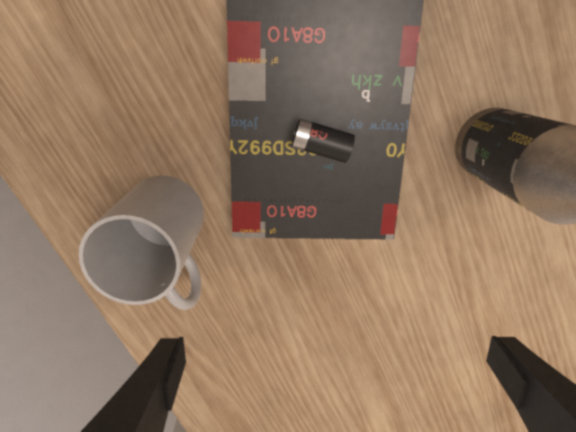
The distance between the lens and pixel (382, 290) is 456 millimeters.
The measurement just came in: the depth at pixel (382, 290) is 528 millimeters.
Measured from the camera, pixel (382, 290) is 528 millimeters away.
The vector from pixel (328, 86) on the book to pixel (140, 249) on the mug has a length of 267 millimeters.
